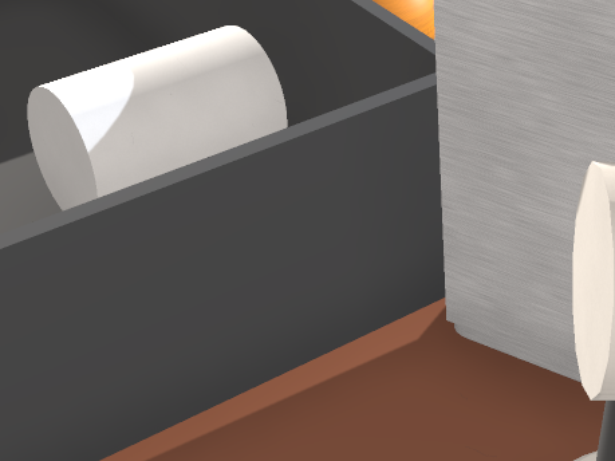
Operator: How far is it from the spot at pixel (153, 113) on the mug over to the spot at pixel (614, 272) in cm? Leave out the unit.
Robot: 30.8
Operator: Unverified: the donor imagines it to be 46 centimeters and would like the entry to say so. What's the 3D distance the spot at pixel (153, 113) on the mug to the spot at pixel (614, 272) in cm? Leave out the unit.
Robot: 30.8
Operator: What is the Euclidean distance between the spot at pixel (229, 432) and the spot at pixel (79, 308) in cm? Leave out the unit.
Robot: 9.7
